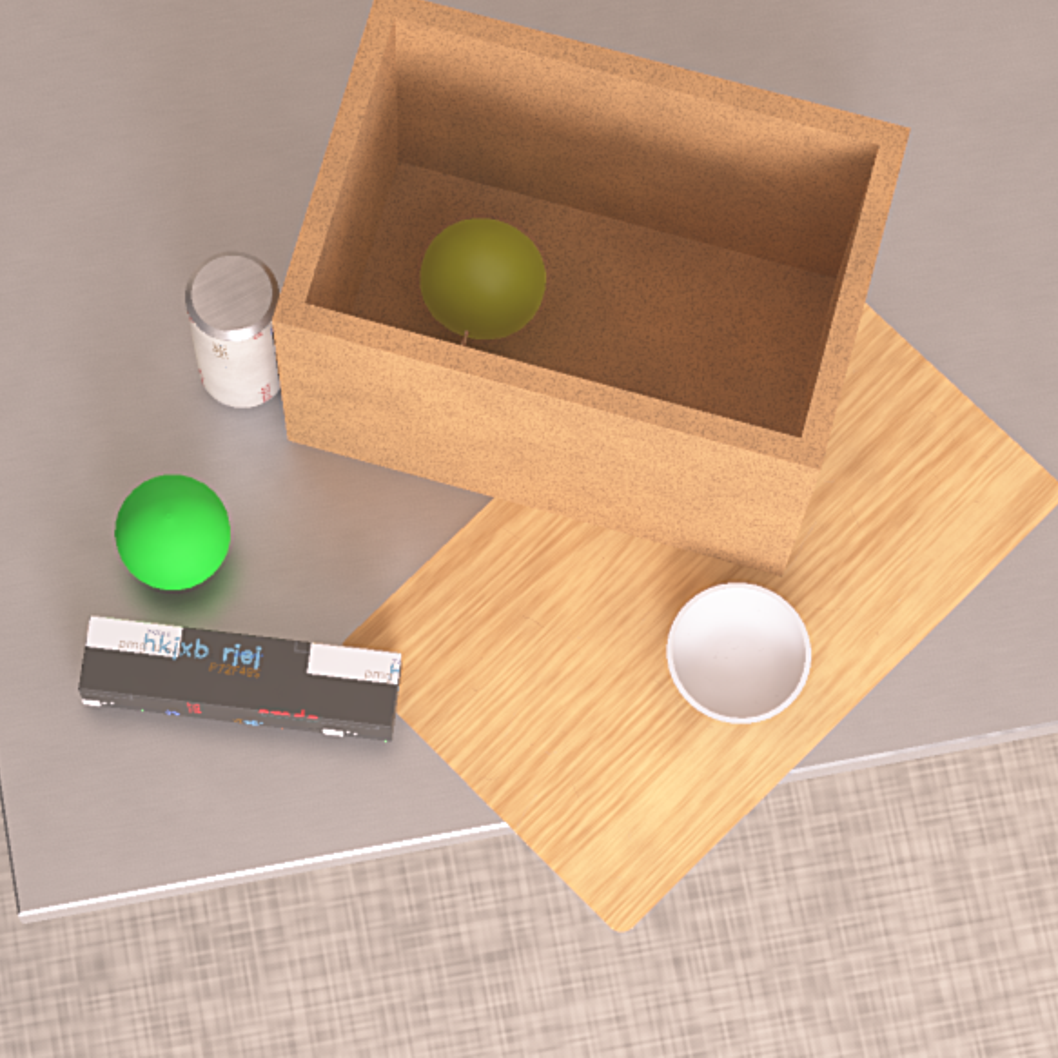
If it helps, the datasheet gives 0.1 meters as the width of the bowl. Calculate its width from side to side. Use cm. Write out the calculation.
Physical span = 10.0 cm (from the question)
So the width is 10.0 cm.
